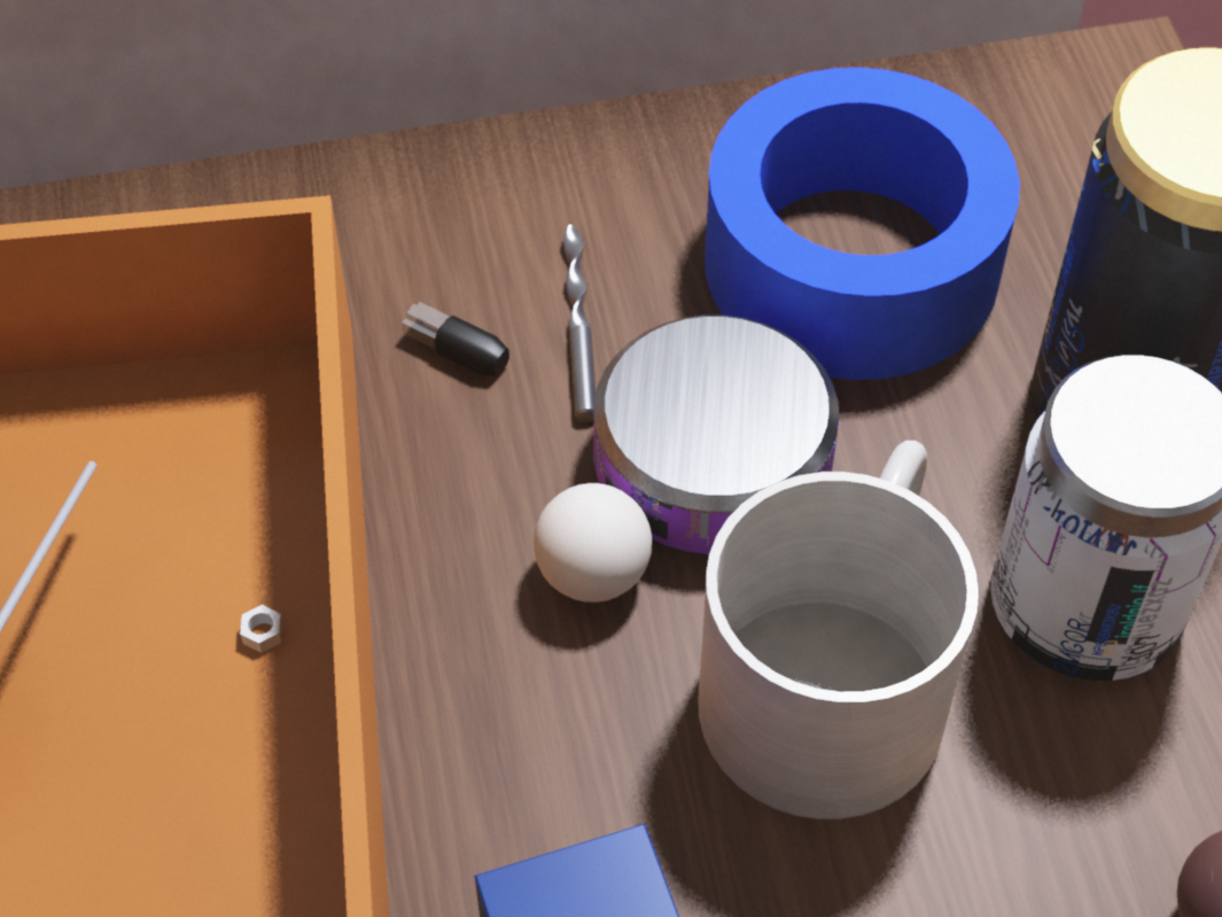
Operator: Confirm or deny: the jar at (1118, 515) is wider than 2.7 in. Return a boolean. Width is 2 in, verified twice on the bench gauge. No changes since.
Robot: false
